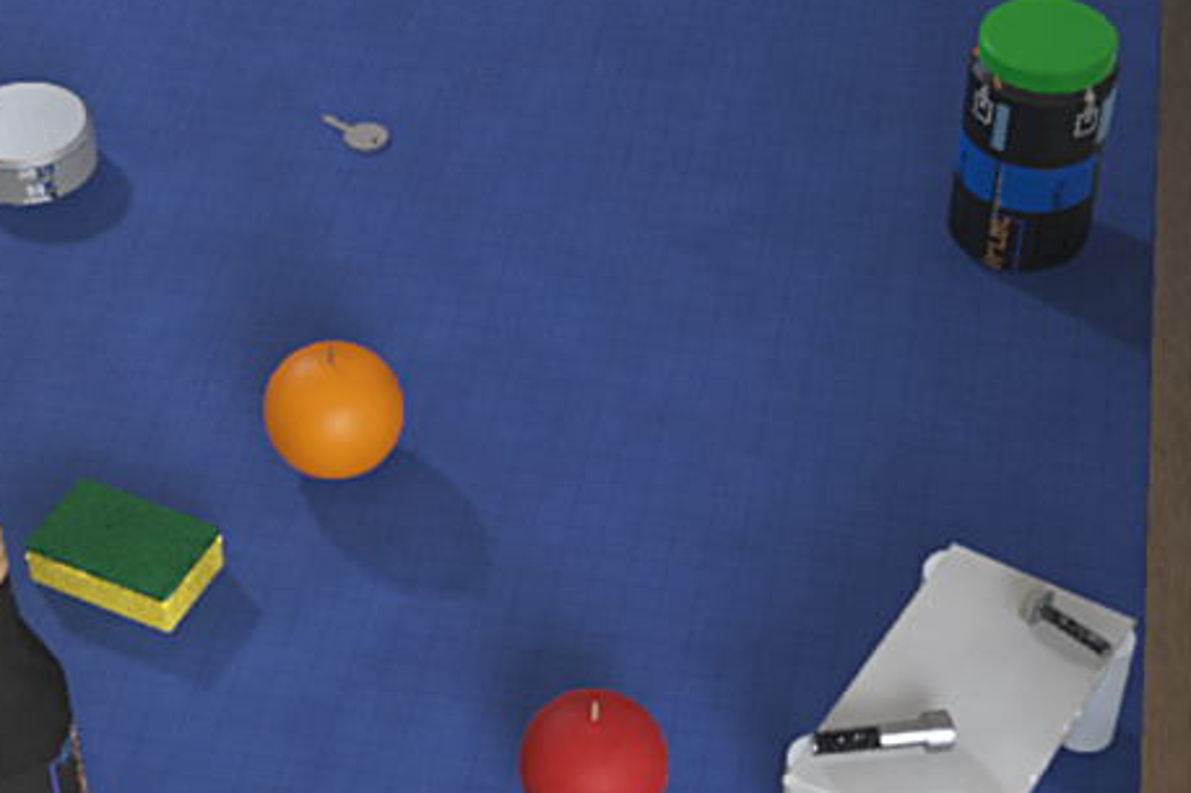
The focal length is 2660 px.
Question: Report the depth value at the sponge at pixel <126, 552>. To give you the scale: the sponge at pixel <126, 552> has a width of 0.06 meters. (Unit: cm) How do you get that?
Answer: Real size: about 6.0 cm (from the question)
Endpoints: (104, 604), (144, 500)
Size in the image = sqrt((144 - 104)^2 + (604 - 500)^2) = 111 px
Depth = focal length * real size / size in the image = 2660 * 6.0 / 111 = 143.8 cm
